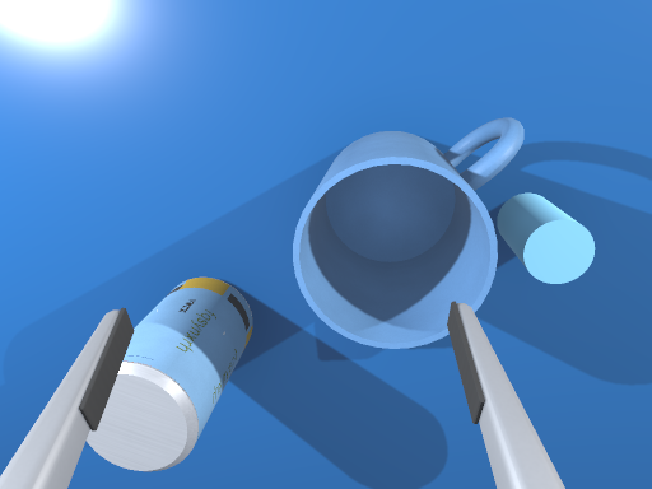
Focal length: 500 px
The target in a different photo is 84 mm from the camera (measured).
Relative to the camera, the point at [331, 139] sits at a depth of 319 mm.
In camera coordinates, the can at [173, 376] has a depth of 249 mm.
